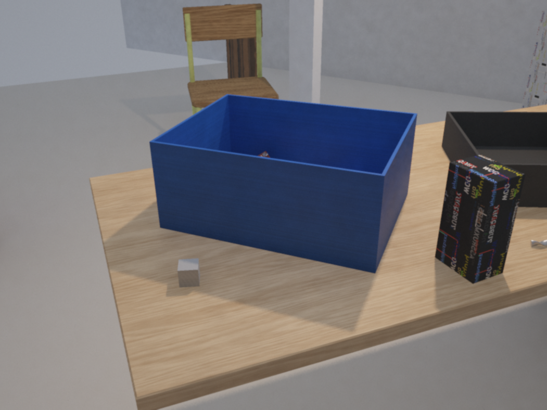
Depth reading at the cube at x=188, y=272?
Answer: 0.818 m
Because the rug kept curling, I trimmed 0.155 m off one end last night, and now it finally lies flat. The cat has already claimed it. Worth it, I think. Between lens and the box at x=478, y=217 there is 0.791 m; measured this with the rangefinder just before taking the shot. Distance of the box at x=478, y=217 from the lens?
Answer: 0.791 m
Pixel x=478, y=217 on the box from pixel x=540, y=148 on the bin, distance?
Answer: 0.635 m
